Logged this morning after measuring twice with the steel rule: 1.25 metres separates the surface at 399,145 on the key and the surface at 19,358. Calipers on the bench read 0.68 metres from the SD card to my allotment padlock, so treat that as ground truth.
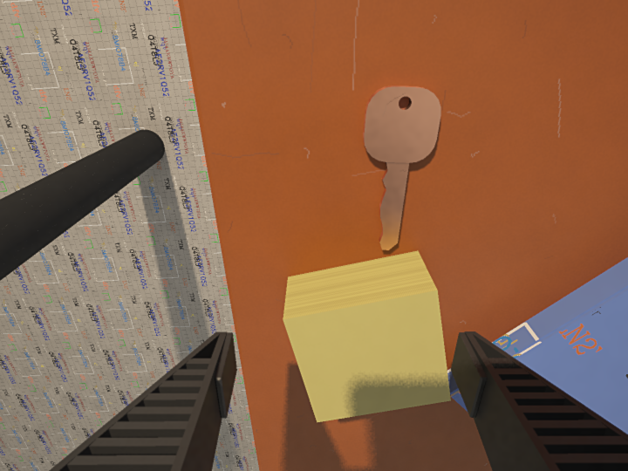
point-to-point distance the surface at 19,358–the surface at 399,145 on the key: 1.25 metres
